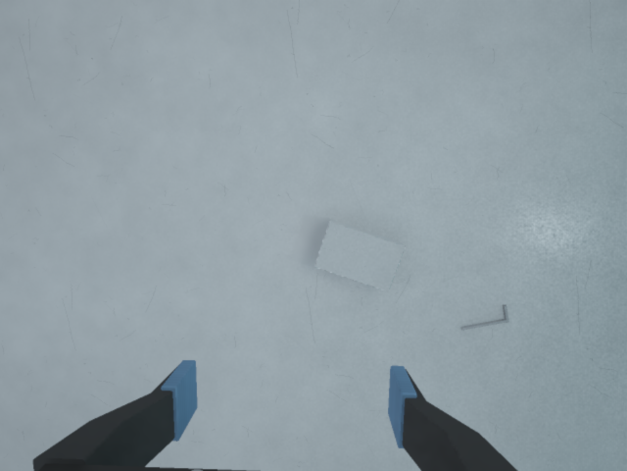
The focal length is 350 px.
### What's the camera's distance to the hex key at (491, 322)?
357 millimetres

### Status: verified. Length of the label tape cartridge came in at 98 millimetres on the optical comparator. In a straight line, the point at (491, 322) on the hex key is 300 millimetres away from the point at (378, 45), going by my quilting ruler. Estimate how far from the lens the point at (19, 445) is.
419 millimetres

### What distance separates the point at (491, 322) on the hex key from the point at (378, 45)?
300 millimetres

